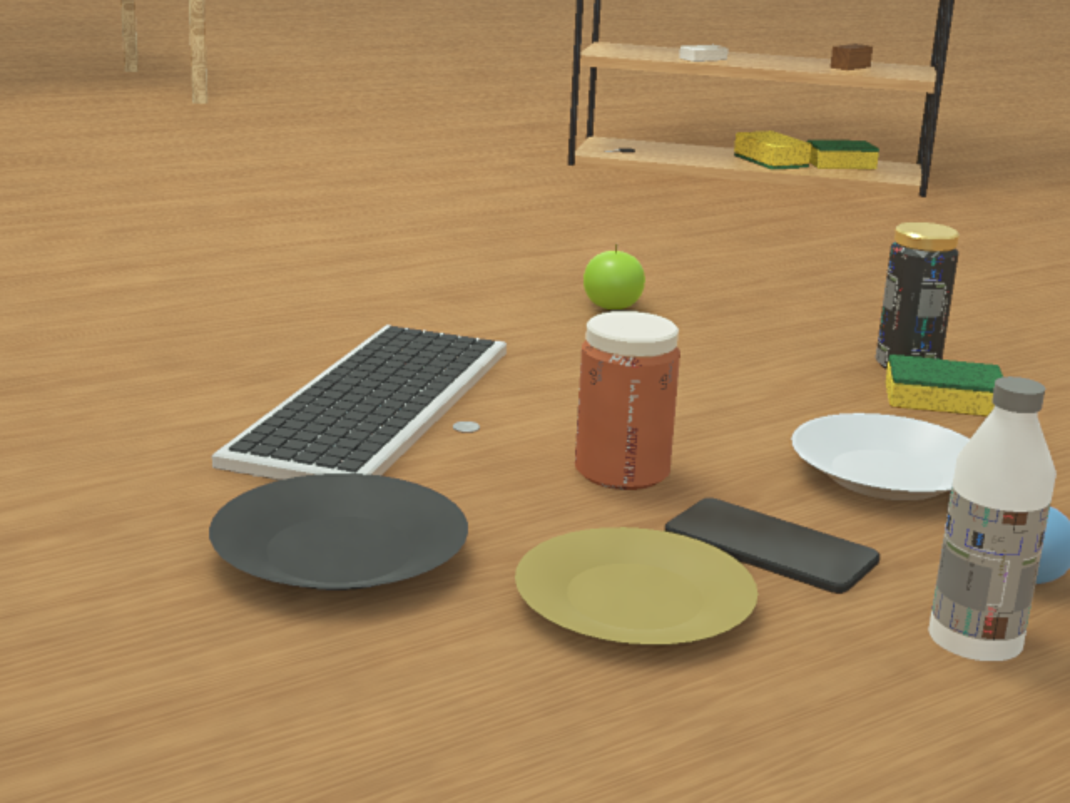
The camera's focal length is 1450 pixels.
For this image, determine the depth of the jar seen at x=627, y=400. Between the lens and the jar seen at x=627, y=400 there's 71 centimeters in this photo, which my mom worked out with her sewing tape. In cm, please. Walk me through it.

Depth ≈ 71.0 cm (from the question)
Answer: 71.0 cm
